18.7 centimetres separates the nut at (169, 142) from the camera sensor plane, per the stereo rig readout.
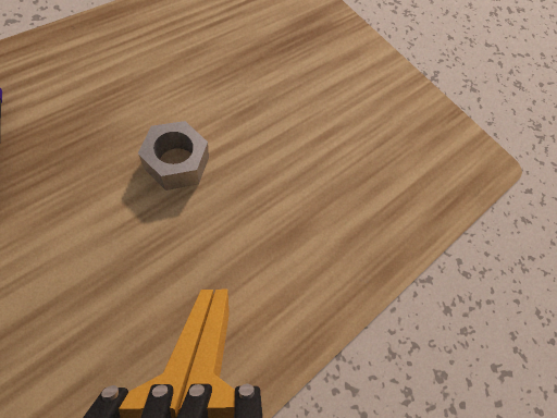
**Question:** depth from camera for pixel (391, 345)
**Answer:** In camera coordinates, pixel (391, 345) has a depth of 17 centimetres.

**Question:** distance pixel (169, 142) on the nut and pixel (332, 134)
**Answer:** The Euclidean distance from pixel (169, 142) on the nut to pixel (332, 134) measures 9.7 centimetres.

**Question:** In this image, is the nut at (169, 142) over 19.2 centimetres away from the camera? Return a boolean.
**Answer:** false

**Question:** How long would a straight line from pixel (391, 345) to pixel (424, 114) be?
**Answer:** The 3D distance between pixel (391, 345) and pixel (424, 114) comes to 15 centimetres.

